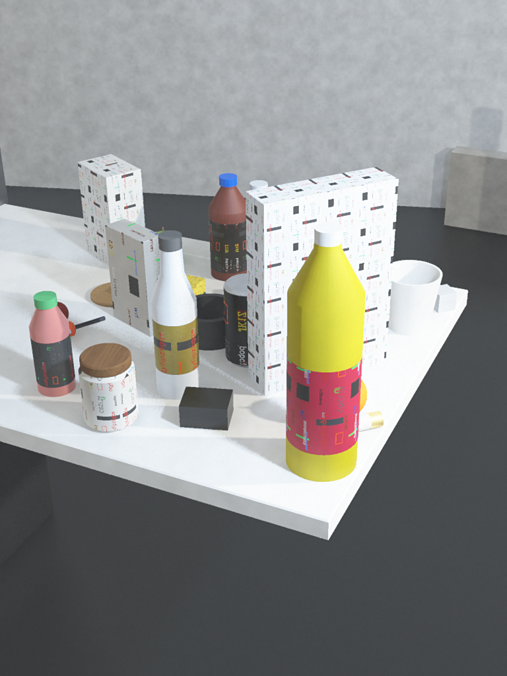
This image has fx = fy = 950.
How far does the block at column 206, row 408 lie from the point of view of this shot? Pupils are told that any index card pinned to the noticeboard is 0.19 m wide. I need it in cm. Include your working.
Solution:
Physical span ≈ 7.2 cm
Edges: (179, 406), (233, 410)
Apparent span = √((233 - 179)² + (410 - 406)²) = 54 px
Distance from the camera = focal length · physical span / apparent span = 950 · 7.2 / 54 = 126.7 cm
